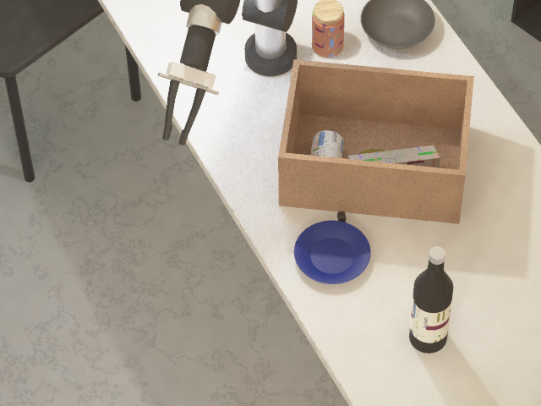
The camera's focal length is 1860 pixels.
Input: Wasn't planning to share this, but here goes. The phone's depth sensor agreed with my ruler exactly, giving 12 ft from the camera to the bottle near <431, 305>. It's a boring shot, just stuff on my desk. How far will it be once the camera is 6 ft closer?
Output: 6 ft.
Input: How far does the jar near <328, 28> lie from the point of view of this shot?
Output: 14 ft.
